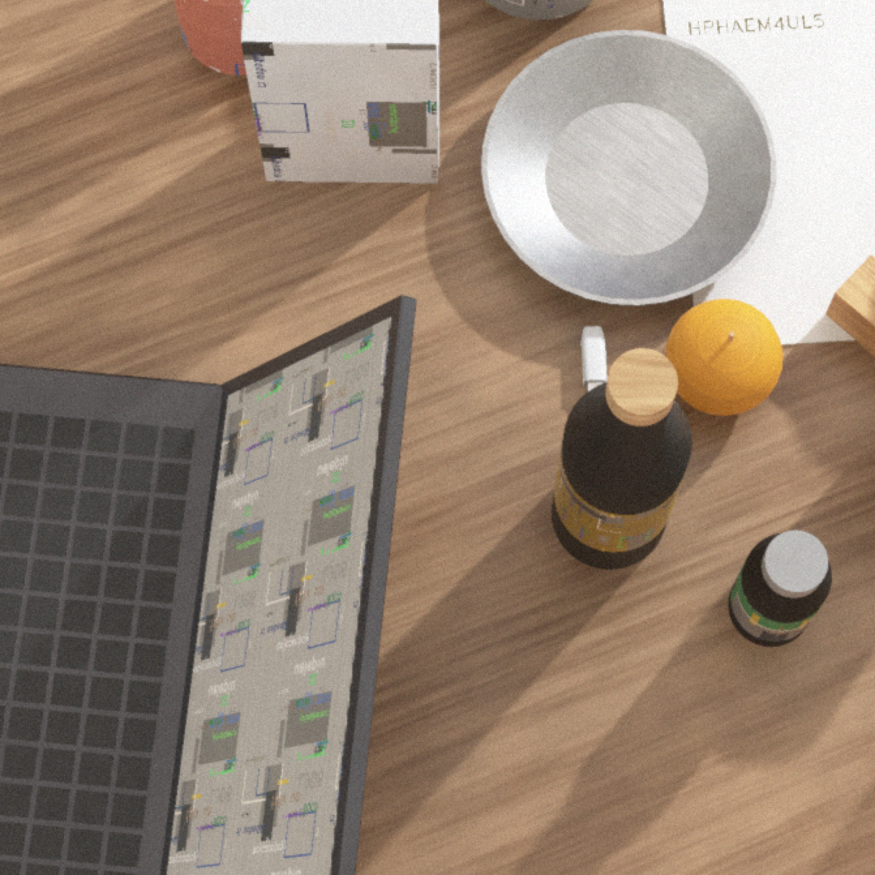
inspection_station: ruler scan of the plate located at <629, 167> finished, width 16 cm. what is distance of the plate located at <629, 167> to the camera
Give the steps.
True size = 16.0 cm (given)
Opposite edges: (483, 156), (774, 178)
Size in the image = sqrt((774 - 483)^2 + (178 - 156)^2) = 292 px
Focal length ≈ 2480 px
Distance = focal length * true size / size in the image = 2480 * 16.0 / 292 = 135.9 cm
